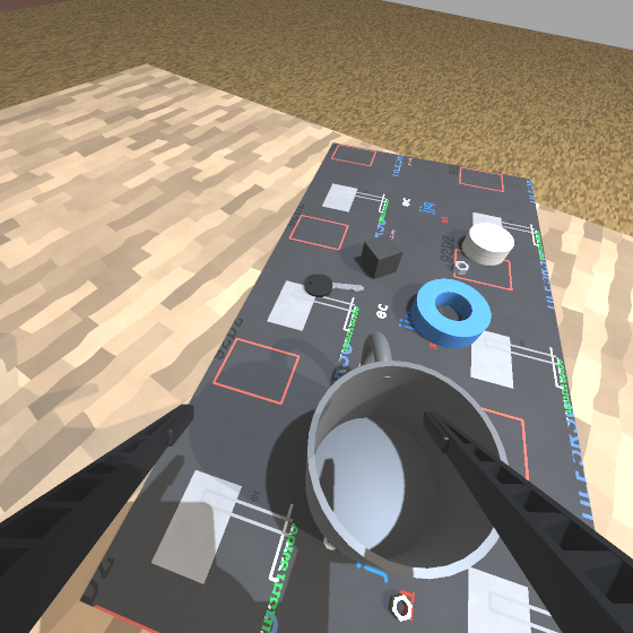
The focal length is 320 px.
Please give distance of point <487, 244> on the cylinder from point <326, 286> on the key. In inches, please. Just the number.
6.8
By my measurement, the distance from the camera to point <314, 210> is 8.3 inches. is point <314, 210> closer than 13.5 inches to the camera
Yes.
